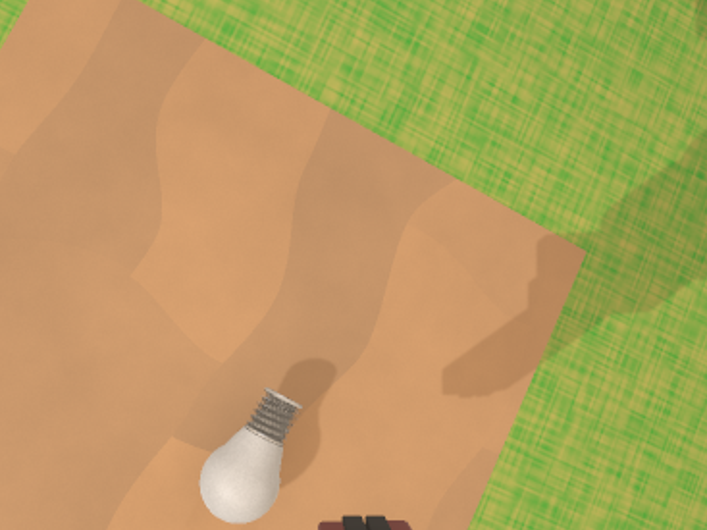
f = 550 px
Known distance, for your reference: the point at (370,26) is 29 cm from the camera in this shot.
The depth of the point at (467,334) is 28 cm.
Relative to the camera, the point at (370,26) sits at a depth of 29 cm.
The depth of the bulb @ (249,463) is 21 cm.
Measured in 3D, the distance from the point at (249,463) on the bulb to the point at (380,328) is 9 cm.
